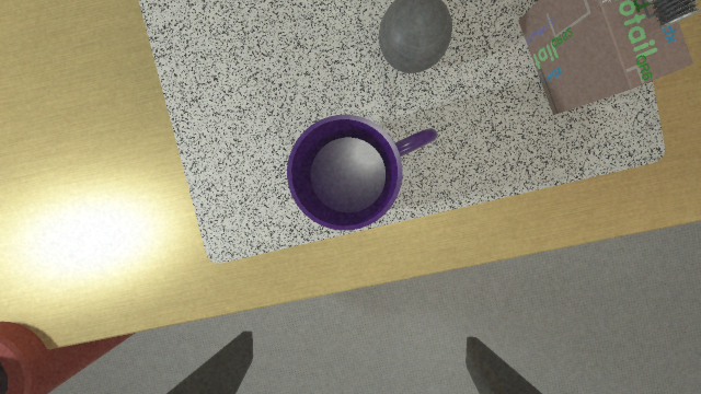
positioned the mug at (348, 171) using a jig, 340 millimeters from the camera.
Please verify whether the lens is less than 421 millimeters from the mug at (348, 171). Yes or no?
Yes.

